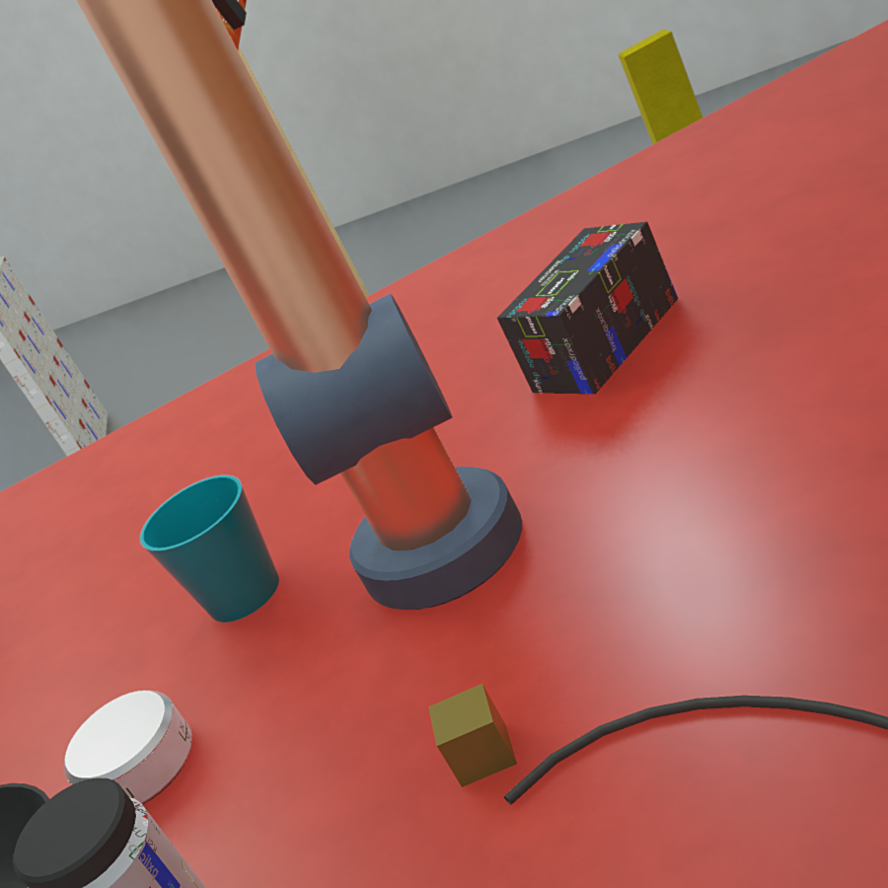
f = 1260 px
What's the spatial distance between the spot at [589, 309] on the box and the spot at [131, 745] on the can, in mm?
473 mm

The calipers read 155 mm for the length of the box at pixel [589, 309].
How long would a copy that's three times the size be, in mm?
465 mm

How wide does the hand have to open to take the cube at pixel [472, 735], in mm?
40 mm

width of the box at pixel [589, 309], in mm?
98 mm

